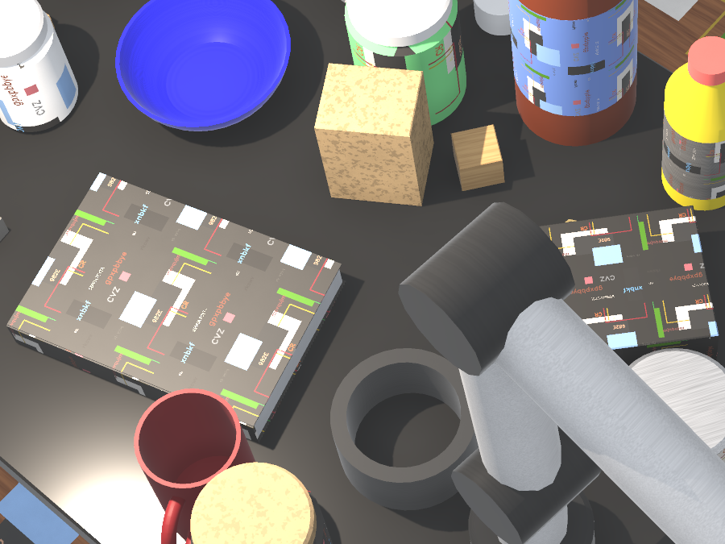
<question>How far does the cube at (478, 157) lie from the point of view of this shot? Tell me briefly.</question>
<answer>141.5 centimetres from the camera.</answer>
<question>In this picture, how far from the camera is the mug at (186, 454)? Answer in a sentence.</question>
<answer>The camera is 134 centimetres from the mug at (186, 454).</answer>
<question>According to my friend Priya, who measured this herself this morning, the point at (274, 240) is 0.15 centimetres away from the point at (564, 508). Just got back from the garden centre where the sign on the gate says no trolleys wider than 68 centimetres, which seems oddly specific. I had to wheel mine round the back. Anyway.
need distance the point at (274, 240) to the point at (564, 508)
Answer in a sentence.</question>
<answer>I think there's been a mix-up: it looks like 30.8 centimetres, not 0.15 centimetres.</answer>
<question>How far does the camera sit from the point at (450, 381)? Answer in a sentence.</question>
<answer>It's about 131.5 centimetres away.</answer>
